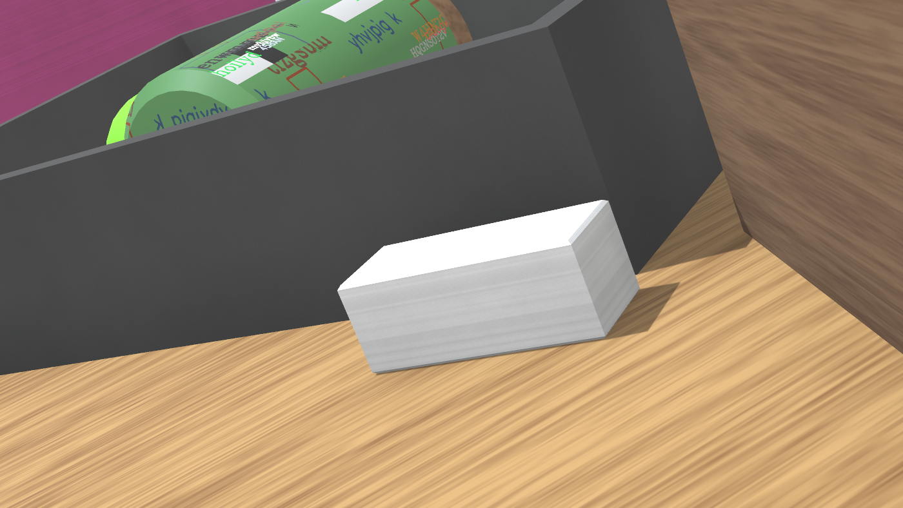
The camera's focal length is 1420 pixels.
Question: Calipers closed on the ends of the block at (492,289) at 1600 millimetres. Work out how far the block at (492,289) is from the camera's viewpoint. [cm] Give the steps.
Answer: 1600 millimetres can't be right, so I'll go by the picture.
Physical size ≈ 8.0 cm
Endpoints: (351, 322), (630, 263)
Size in pixels = √((630 - 351)² + (322 - 263)²) = 285 px
Distance = focal length × physical size / size in pixels = 1420 × 8.0 / 285 = 39.9 cm
